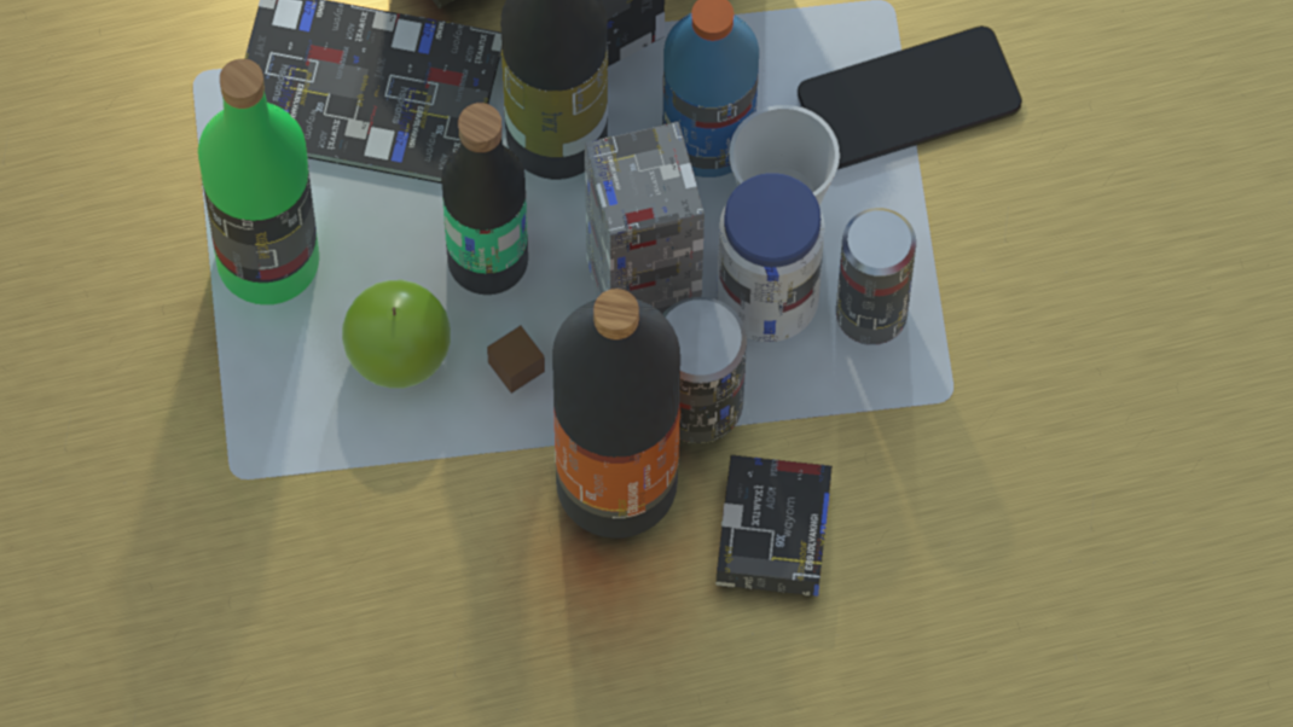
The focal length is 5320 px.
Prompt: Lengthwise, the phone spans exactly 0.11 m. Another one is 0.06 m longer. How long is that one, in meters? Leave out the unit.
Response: 0.17

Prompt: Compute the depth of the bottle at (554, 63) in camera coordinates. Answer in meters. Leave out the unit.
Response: 2.89

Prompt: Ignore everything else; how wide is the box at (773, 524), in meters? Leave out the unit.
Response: 0.06

